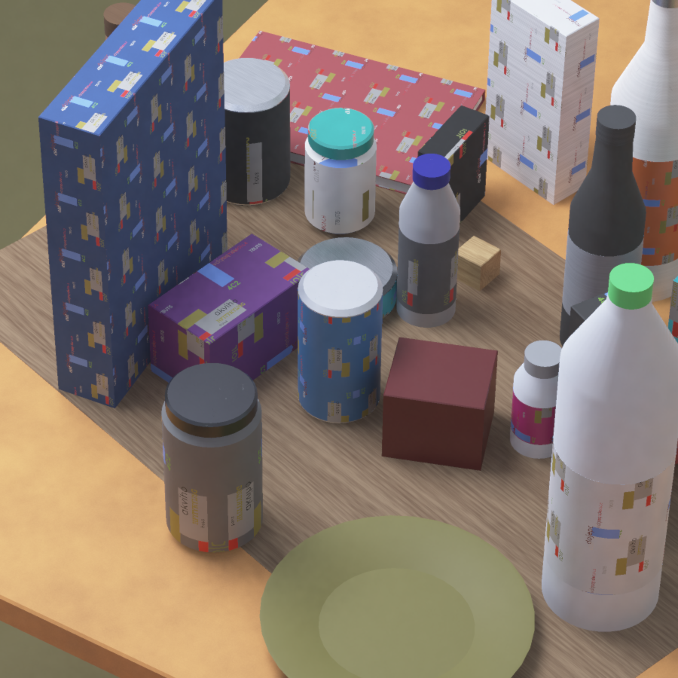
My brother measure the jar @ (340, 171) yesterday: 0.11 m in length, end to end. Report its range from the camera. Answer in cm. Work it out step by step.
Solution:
Actual size = 11.0 cm (from the question)
Endpoints: (340, 108), (340, 233)
Apparent size = 233 - 108 = 125 px
Focal length ~ 2970 px
Depth = focal length * actual size / apparent size = 2970 * 11.0 / 125 = 261.4 cm
